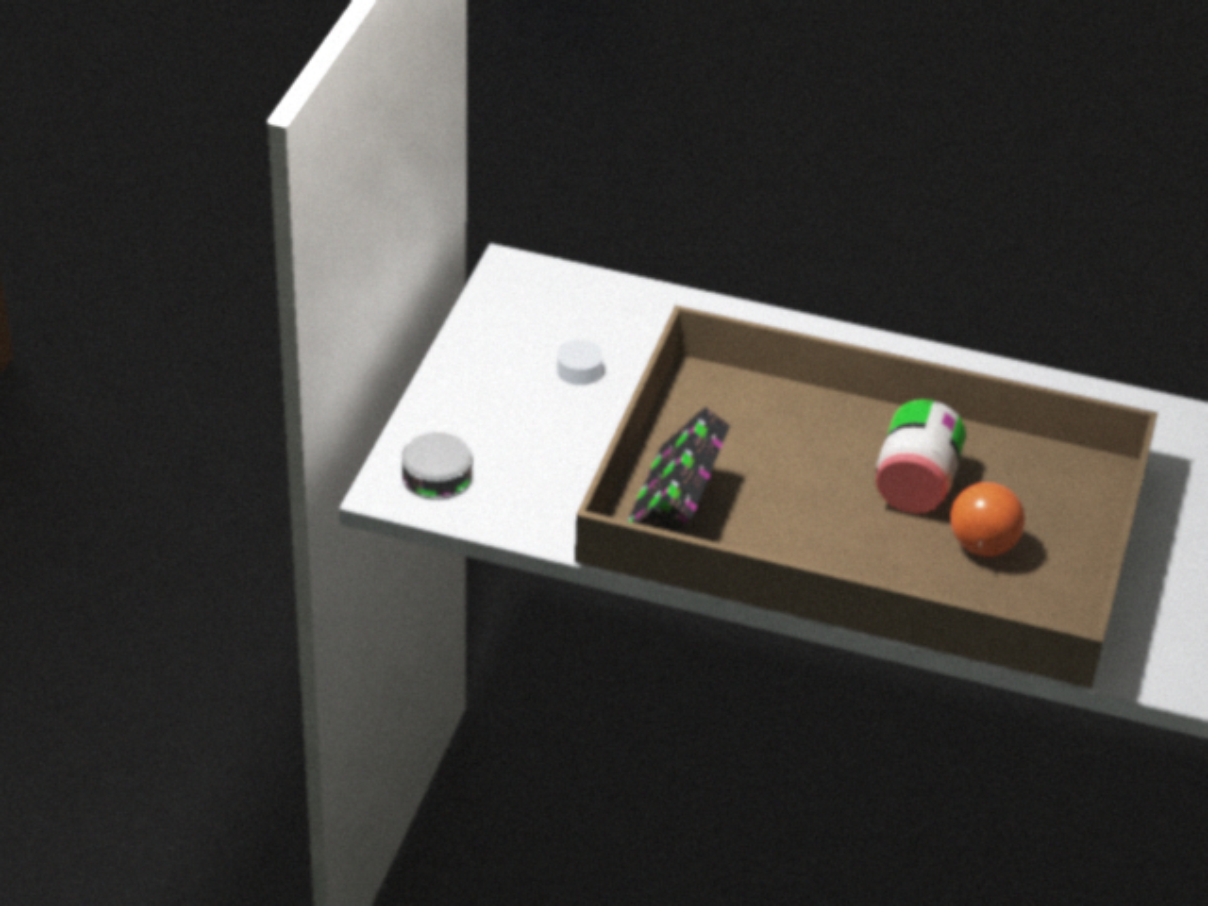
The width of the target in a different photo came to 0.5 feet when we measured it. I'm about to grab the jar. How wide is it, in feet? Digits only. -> 0.3
